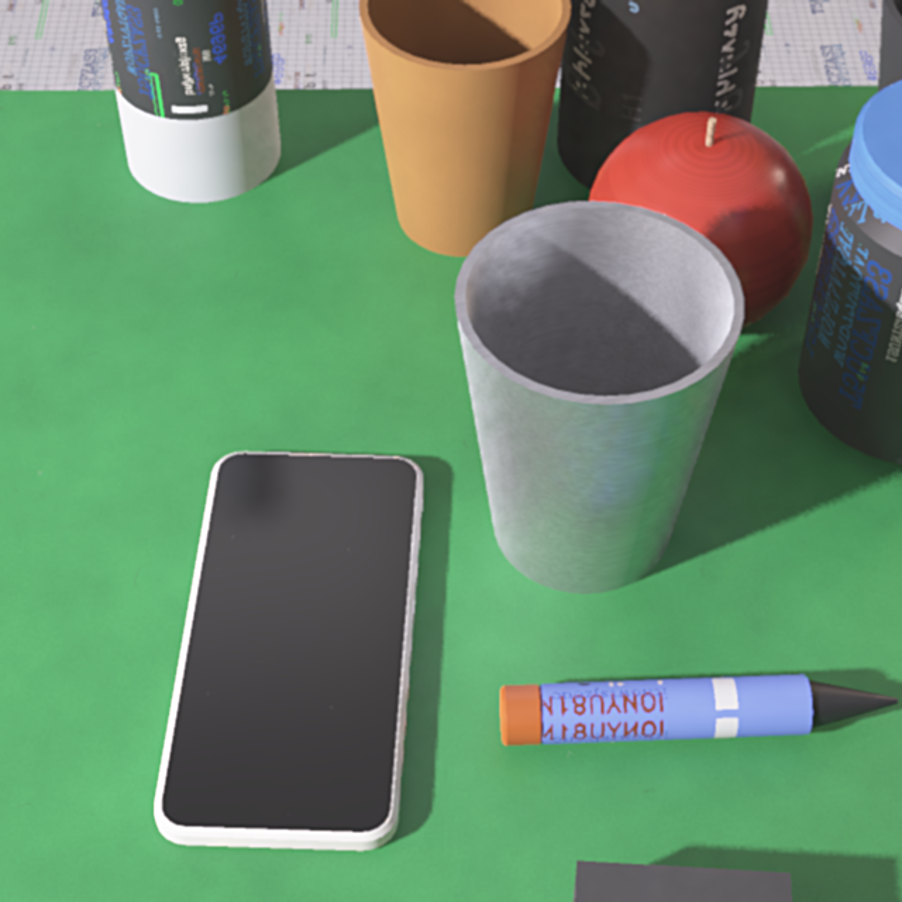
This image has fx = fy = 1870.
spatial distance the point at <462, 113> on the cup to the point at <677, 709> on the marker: 22 centimetres
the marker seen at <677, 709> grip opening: 2 centimetres
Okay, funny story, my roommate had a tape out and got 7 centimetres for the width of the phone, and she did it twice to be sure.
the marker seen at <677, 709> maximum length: 12 centimetres
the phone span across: 7 centimetres
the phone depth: 58 centimetres
